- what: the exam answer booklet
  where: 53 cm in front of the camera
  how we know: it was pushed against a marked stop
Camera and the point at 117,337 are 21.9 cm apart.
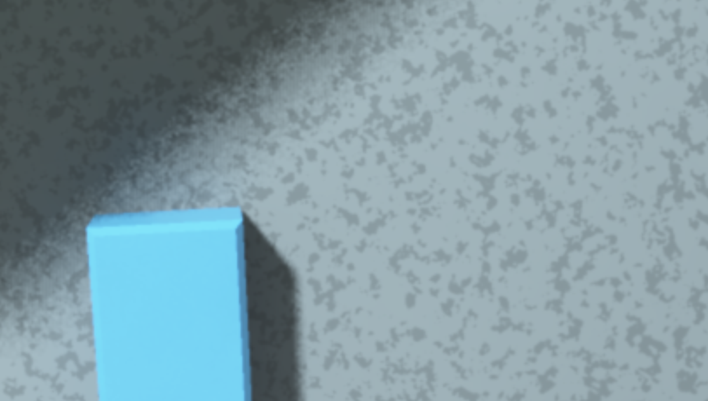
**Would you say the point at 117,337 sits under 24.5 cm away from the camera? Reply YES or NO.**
YES.

